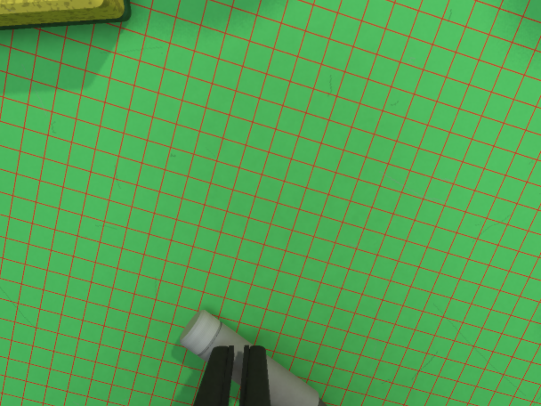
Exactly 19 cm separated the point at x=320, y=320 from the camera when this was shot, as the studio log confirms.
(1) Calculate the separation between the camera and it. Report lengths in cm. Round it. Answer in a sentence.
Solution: The depth is 19 cm.
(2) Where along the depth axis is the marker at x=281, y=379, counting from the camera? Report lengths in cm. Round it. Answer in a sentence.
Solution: The camera is 18 cm from the marker at x=281, y=379.
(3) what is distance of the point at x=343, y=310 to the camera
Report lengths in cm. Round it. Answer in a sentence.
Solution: The depth is 19 cm.
